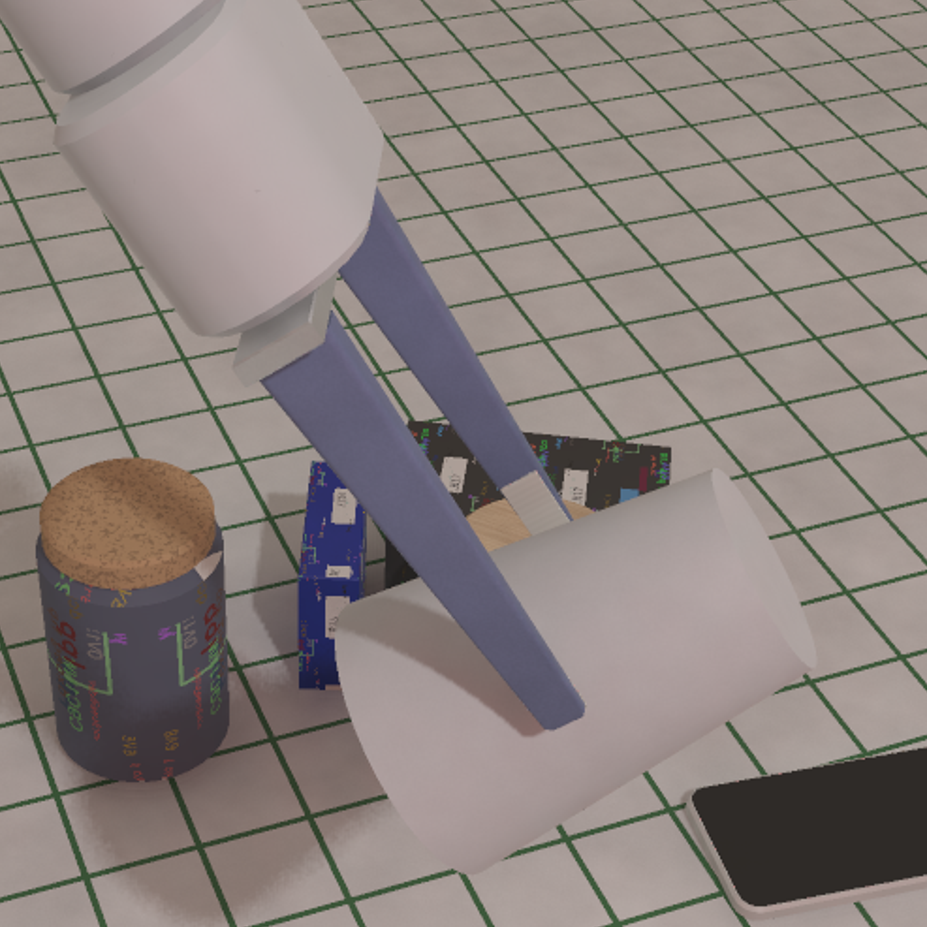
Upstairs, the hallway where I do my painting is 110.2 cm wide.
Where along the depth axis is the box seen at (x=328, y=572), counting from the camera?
89.6 cm
